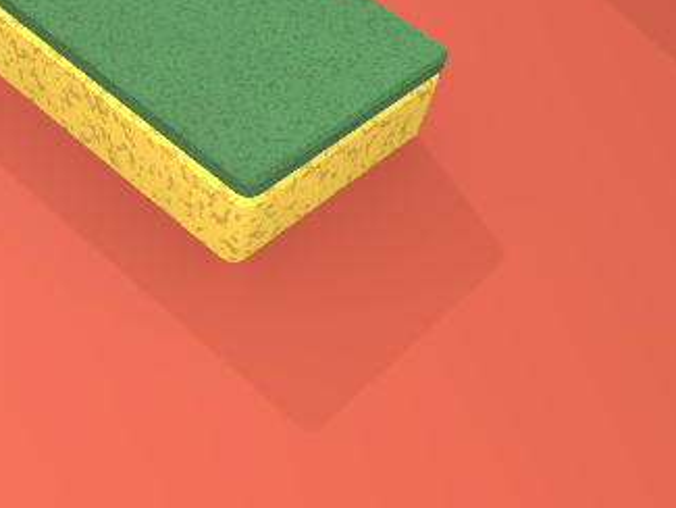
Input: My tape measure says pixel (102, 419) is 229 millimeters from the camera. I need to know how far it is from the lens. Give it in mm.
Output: 229
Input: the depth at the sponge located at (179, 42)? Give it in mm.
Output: 272
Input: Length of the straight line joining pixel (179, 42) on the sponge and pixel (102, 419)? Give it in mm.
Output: 105
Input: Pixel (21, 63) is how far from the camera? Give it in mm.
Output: 281
